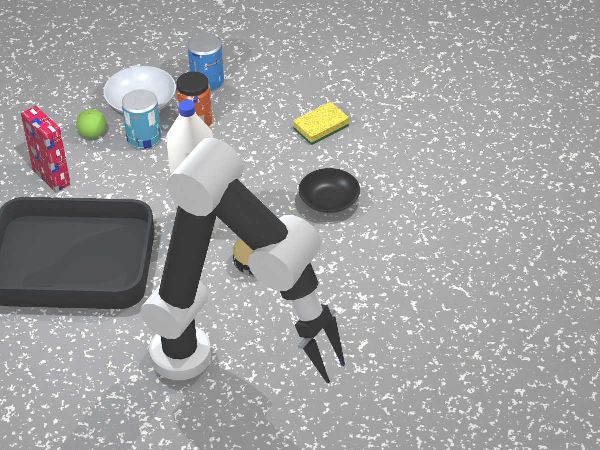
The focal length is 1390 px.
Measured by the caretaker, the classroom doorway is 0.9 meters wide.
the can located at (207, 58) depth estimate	2.99 meters
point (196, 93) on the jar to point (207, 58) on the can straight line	0.13 meters
